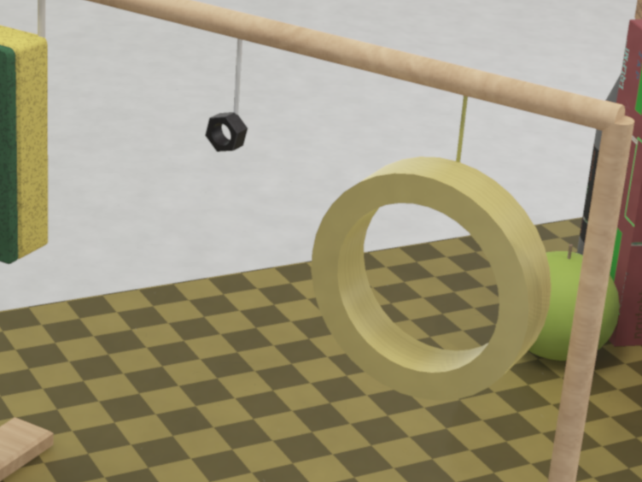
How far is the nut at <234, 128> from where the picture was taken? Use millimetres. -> 709mm.
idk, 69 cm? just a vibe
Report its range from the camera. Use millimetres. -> I'd say 709mm.
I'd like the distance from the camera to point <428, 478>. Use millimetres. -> It's roughly 965mm from the lens.
